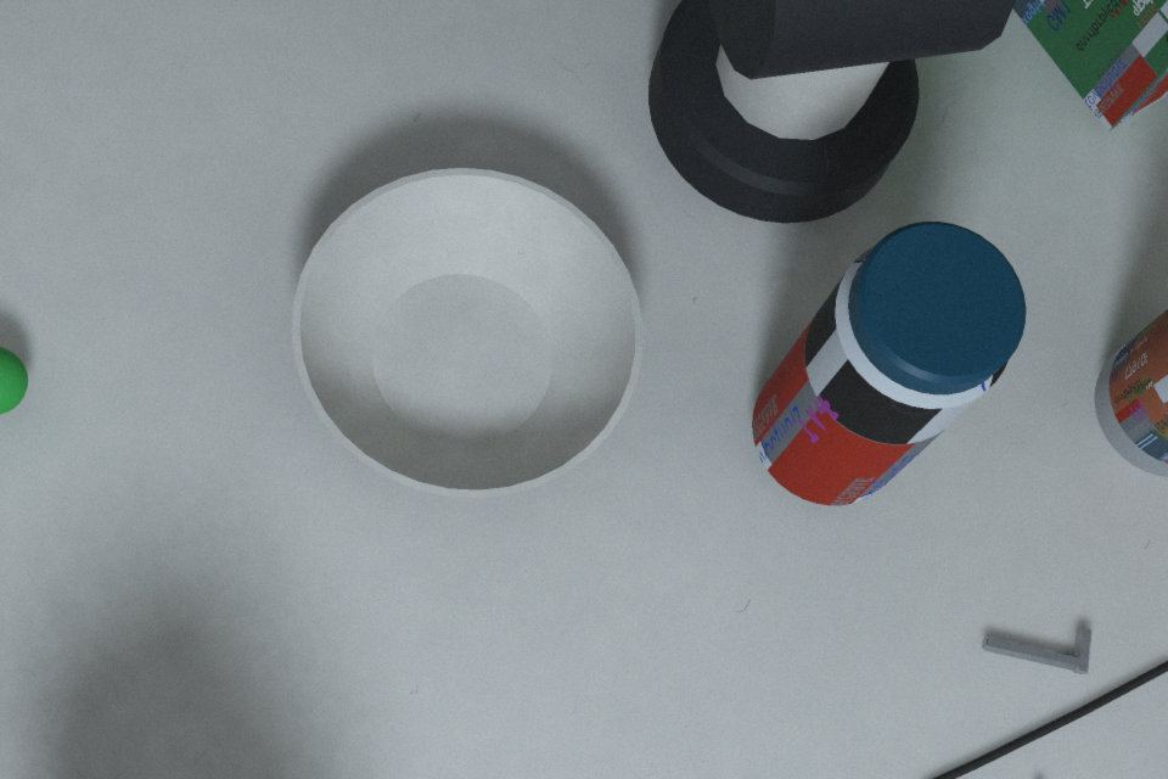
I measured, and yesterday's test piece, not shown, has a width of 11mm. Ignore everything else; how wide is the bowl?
131mm

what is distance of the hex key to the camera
722mm

